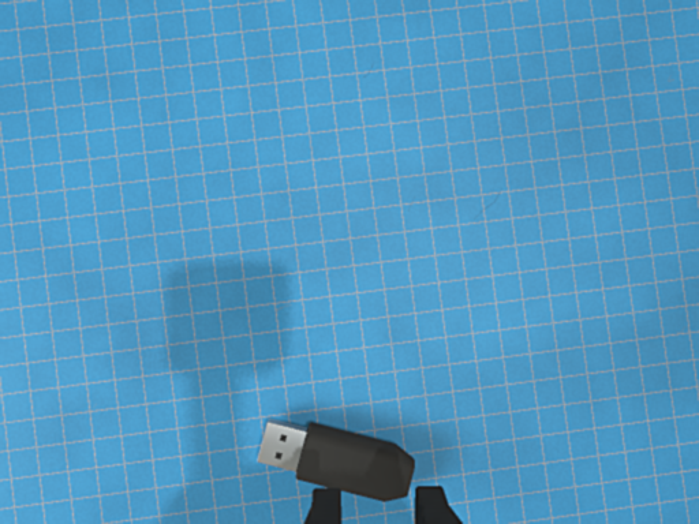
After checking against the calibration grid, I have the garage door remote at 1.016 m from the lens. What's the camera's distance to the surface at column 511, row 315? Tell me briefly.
Roughly 0.167 m from the viewpoint.

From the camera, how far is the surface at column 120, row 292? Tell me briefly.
The surface at column 120, row 292 sits about 0.164 m away.

